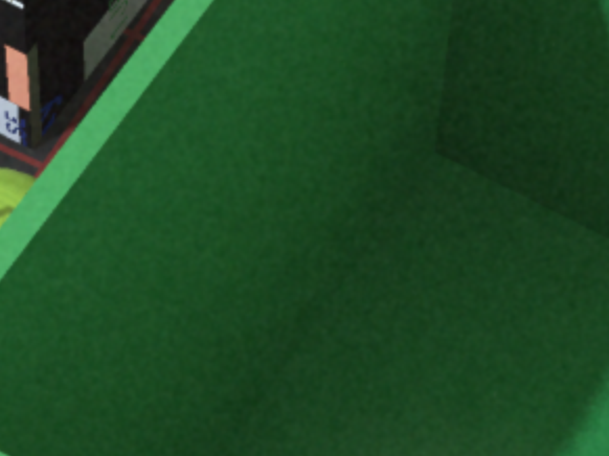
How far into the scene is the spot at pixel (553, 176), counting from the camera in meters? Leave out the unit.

0.947

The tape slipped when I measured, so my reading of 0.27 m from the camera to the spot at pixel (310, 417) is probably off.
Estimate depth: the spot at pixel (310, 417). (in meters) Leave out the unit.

0.92

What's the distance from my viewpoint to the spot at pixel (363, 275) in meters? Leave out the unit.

0.946

